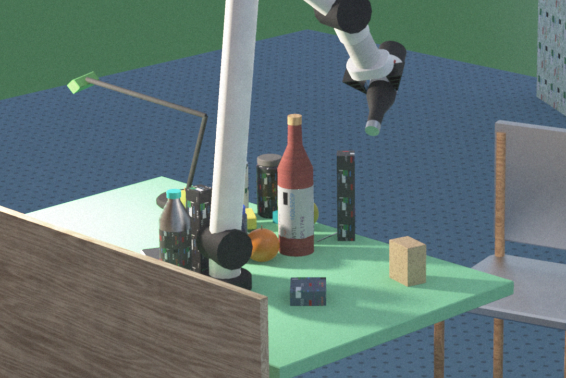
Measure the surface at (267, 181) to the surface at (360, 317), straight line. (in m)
0.68
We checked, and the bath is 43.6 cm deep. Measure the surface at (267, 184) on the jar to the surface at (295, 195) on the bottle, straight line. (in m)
0.28
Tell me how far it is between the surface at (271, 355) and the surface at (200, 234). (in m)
0.43
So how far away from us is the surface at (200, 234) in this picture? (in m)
4.39
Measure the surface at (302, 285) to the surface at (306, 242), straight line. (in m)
0.28
